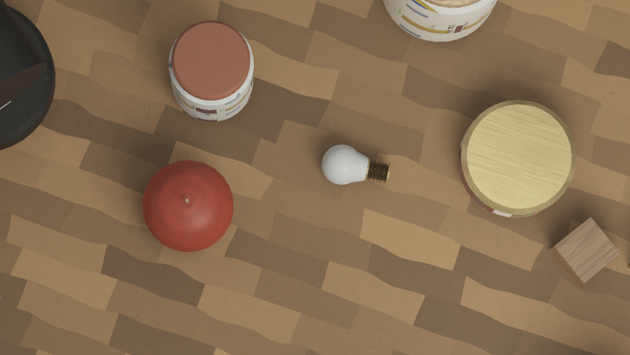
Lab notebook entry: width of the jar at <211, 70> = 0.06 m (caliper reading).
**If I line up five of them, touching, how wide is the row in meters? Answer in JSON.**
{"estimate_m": 0.3}

